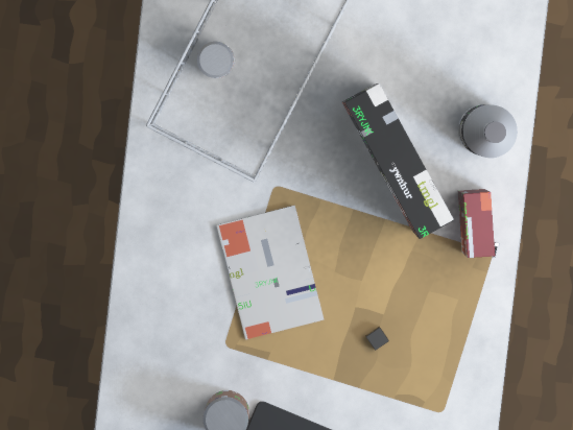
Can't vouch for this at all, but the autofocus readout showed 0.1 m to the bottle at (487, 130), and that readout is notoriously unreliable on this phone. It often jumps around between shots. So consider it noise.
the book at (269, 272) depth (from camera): 5.07 m
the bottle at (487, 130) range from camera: 4.77 m
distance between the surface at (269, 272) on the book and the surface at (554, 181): 0.85 m
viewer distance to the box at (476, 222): 4.91 m
